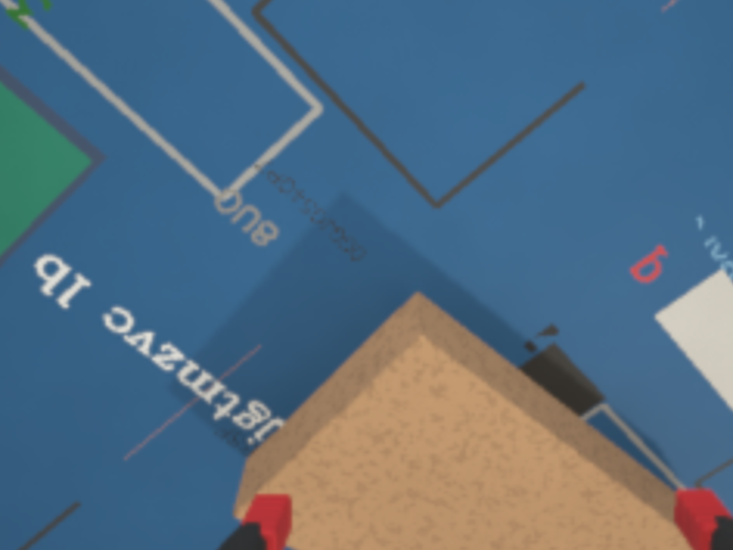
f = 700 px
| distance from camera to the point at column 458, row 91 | 216 mm |
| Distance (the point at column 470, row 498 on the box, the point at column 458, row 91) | 143 mm |
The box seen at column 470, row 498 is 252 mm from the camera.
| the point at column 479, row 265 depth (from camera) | 243 mm |
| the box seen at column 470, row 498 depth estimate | 252 mm |
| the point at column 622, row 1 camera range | 202 mm |
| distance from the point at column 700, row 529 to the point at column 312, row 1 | 170 mm |
